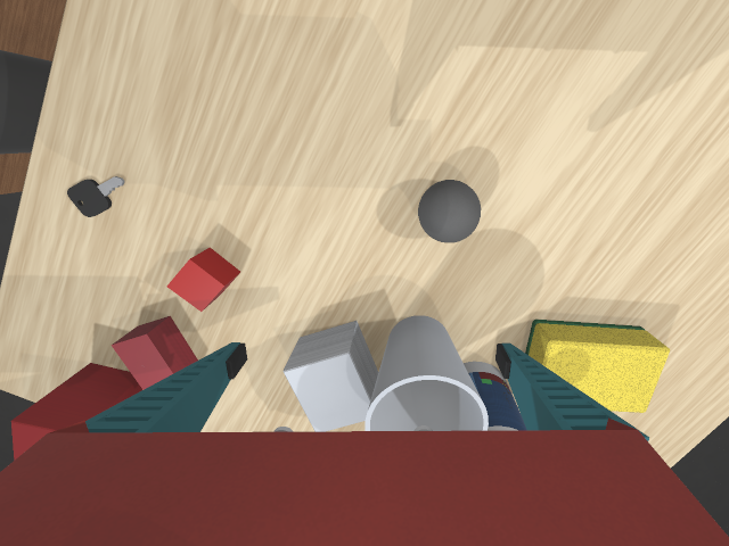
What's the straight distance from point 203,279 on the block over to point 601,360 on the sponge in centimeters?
29.9
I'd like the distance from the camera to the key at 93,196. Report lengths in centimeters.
28.2
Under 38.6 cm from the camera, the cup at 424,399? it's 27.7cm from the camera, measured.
yes
